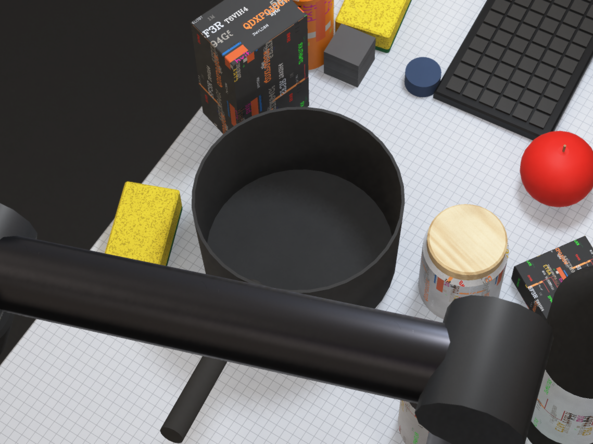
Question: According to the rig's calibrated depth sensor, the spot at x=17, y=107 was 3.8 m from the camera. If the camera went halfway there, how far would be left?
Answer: 1.9 m.

